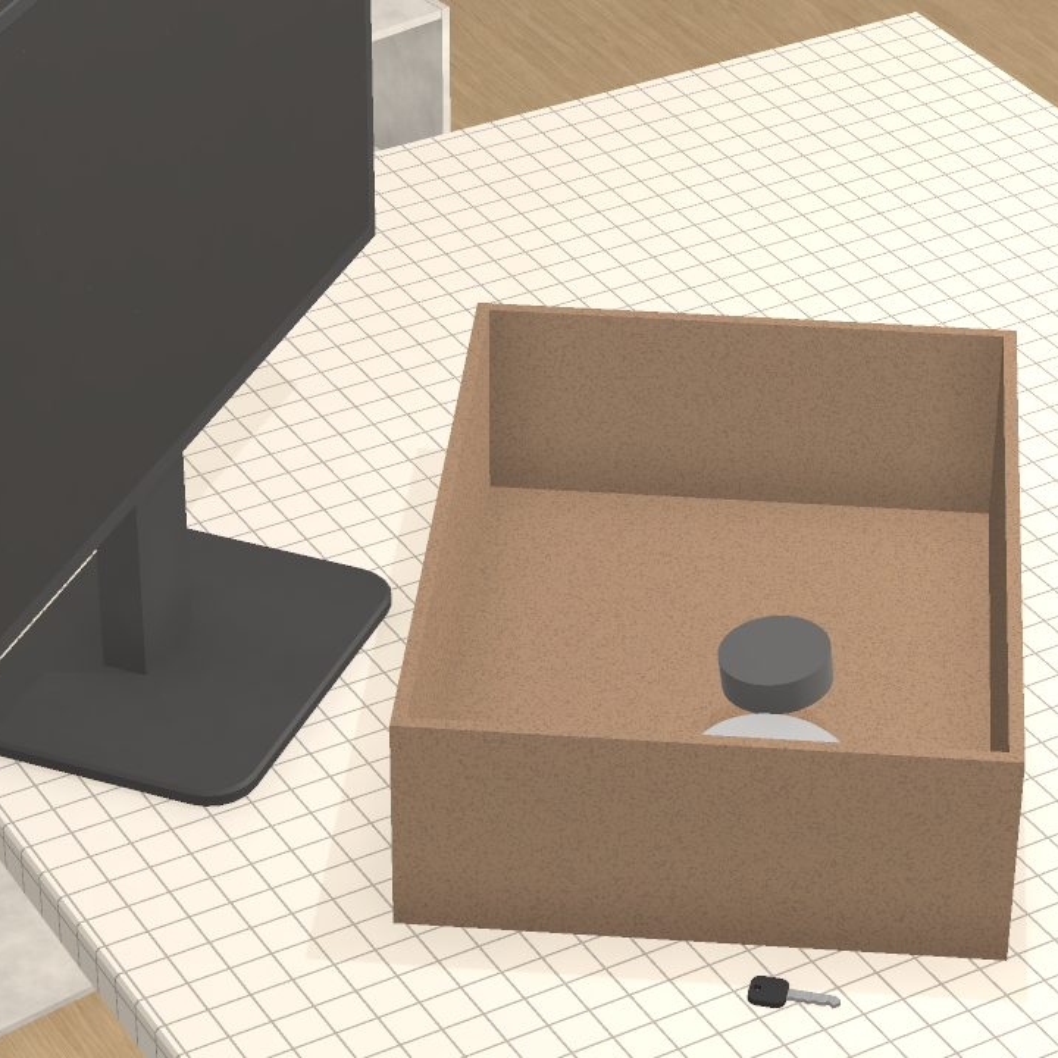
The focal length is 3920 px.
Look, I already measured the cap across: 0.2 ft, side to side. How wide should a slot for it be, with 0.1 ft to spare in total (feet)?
0.3
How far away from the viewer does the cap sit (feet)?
7
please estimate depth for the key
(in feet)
6.6
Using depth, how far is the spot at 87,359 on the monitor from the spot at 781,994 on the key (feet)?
1.6
